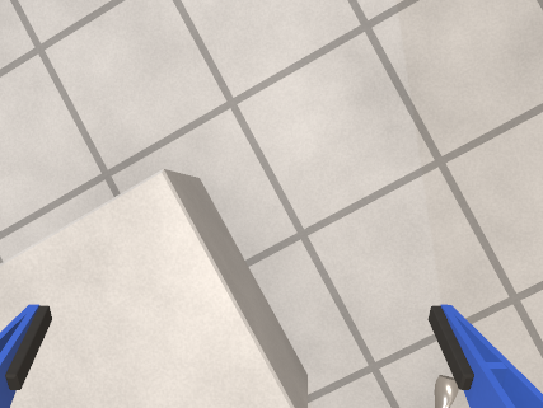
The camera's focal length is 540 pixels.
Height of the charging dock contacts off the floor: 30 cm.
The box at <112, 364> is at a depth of 14 cm.
